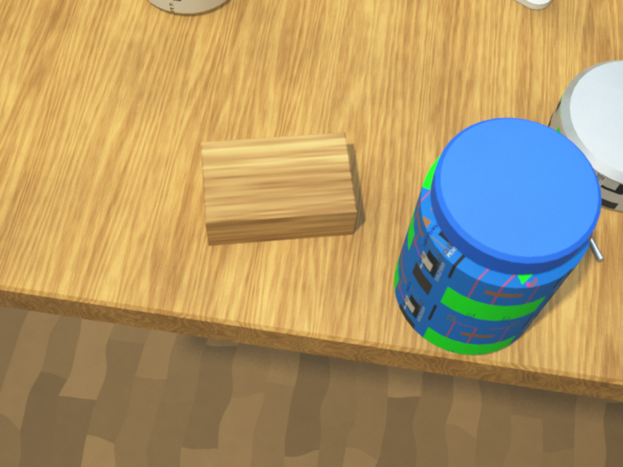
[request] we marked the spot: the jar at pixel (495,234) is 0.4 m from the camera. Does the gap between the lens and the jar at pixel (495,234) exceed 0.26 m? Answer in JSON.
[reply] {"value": true}
